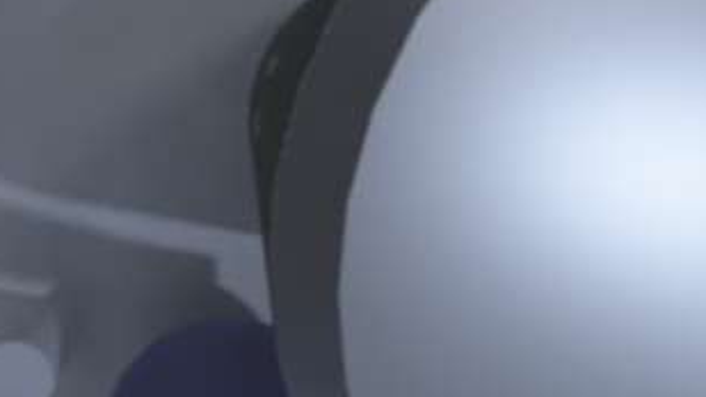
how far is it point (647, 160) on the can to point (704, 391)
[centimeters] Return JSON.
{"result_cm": 1.5}
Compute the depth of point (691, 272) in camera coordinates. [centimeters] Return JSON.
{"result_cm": 3.9}
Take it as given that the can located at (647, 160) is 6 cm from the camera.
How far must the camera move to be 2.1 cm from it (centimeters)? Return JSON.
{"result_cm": 3.9}
